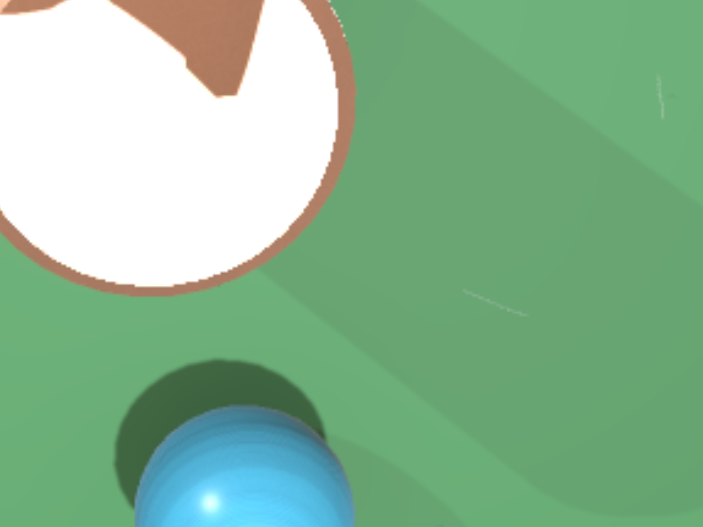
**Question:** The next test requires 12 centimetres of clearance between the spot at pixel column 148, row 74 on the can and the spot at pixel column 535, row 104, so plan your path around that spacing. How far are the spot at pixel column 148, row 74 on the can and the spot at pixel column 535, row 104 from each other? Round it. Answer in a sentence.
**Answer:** They're about 16 centimetres apart.

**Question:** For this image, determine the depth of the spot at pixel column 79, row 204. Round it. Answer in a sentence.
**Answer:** The spot at pixel column 79, row 204 sits about 28 centimetres away.

